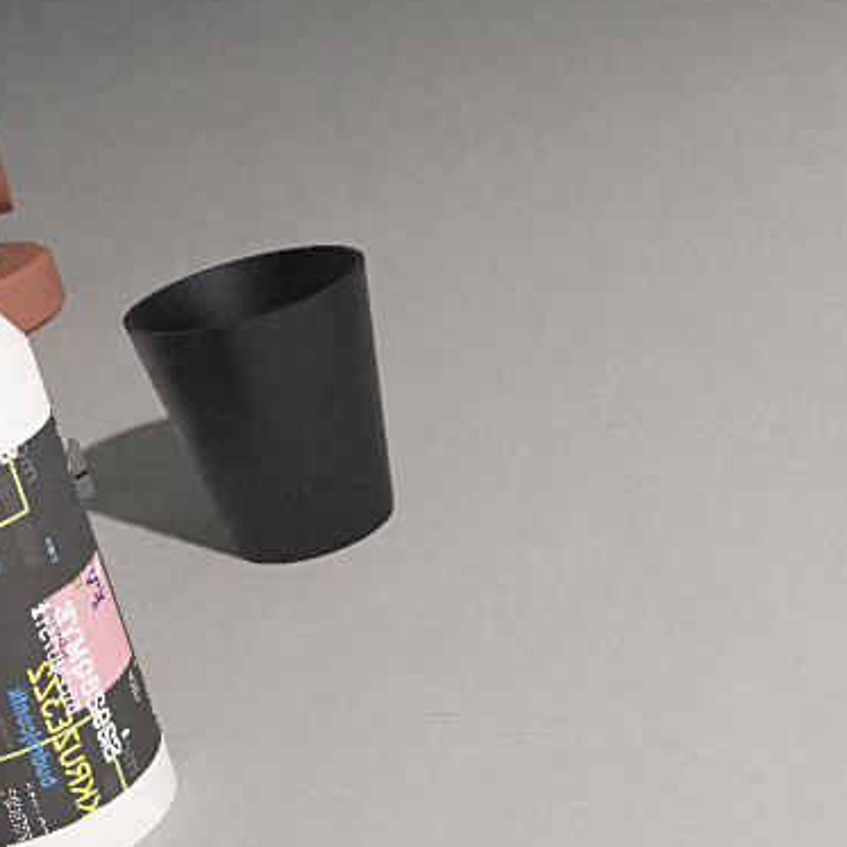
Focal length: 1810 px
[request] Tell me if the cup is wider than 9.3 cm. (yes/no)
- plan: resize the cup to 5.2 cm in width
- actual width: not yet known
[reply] no
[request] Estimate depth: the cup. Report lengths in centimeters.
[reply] About 60.6 cm from the camera.
